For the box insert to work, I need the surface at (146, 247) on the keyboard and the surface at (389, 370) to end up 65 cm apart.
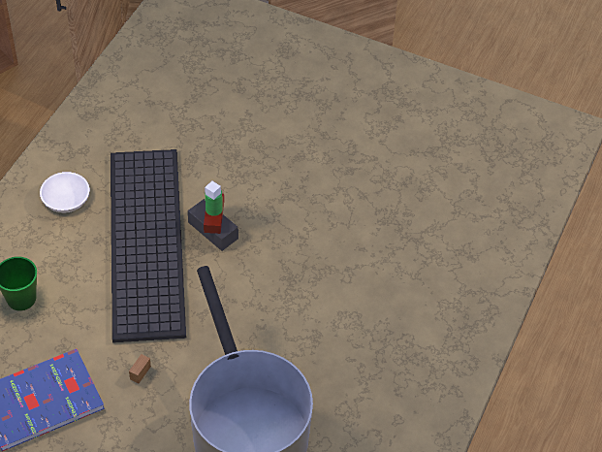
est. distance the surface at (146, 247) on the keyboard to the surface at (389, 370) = 50 cm
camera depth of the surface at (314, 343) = 242 cm
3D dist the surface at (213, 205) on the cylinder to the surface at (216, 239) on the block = 7 cm
